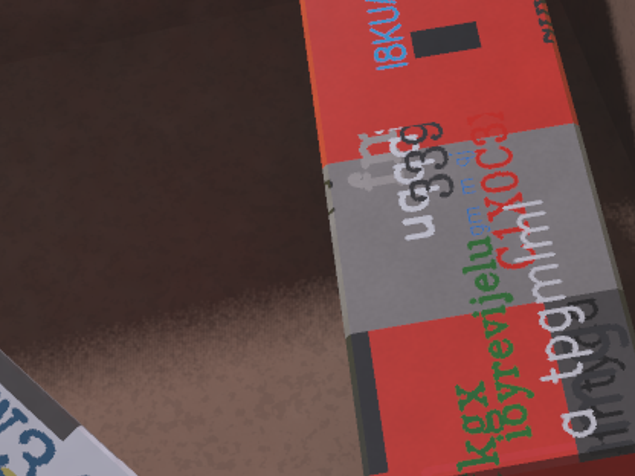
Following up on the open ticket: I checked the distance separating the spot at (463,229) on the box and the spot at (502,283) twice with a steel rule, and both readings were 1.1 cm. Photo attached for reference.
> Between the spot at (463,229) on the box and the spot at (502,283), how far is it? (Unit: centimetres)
1.1 cm
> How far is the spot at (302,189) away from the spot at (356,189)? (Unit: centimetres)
17 cm
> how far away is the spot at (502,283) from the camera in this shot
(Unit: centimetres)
22.4 cm
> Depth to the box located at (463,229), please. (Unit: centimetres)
23.1 cm
